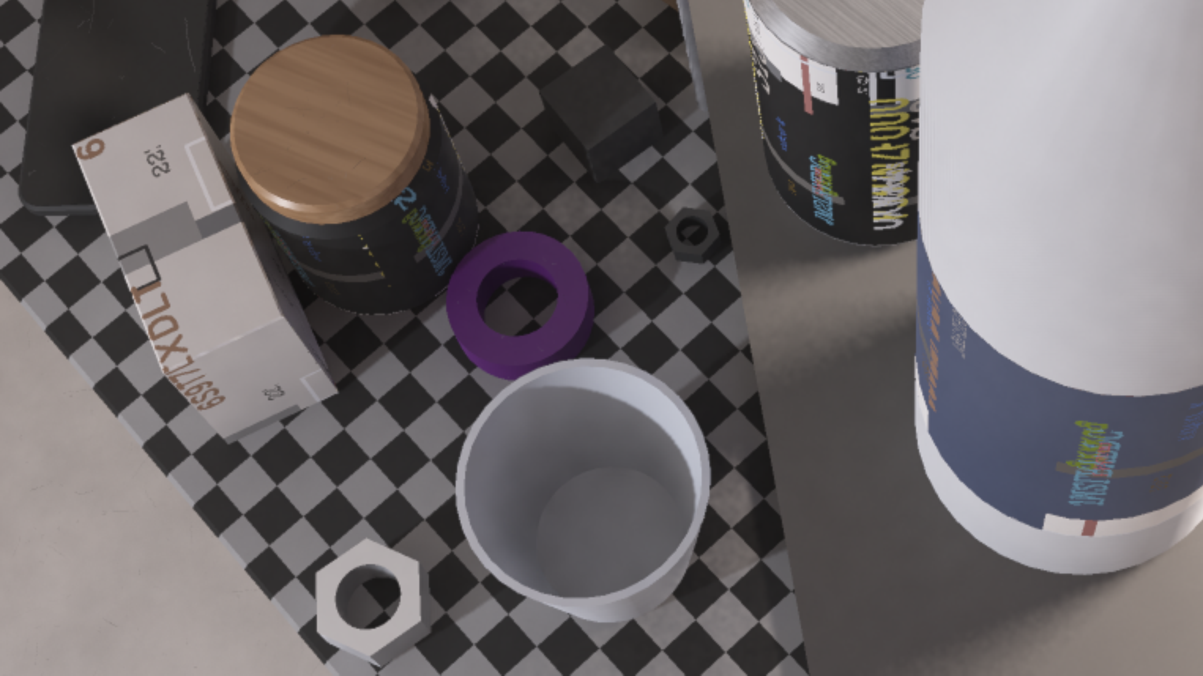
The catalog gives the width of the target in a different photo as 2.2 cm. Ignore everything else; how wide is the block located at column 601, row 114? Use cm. 4 cm
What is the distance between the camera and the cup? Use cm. 88 cm
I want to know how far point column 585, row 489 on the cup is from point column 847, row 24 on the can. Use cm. 37 cm
